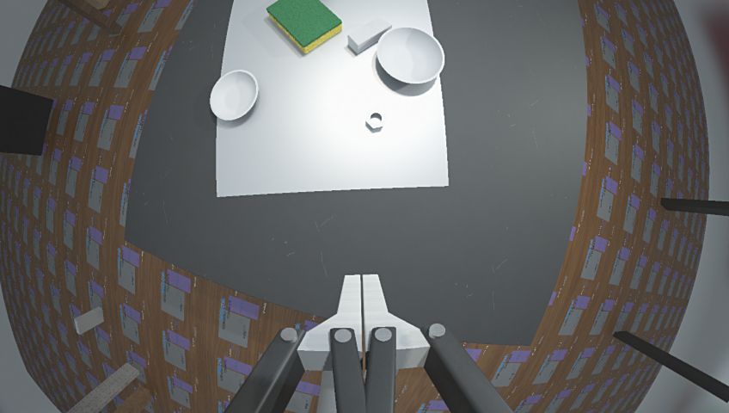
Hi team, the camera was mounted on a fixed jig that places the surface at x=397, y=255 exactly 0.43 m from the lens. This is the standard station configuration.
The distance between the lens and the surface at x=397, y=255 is 0.43 m.
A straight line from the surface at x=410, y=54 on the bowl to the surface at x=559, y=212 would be 0.43 m long.
